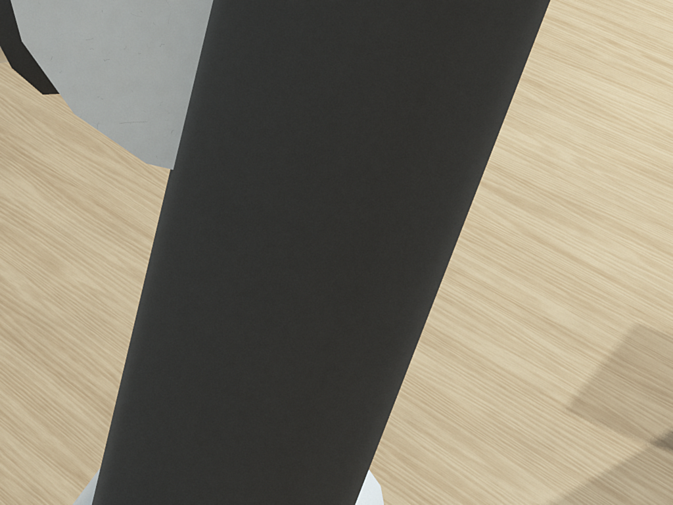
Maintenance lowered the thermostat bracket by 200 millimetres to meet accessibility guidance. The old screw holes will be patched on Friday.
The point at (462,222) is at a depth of 374 millimetres.
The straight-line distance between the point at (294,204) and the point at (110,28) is 68 millimetres.
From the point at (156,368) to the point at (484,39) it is 134 millimetres.
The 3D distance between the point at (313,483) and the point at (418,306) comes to 61 millimetres.
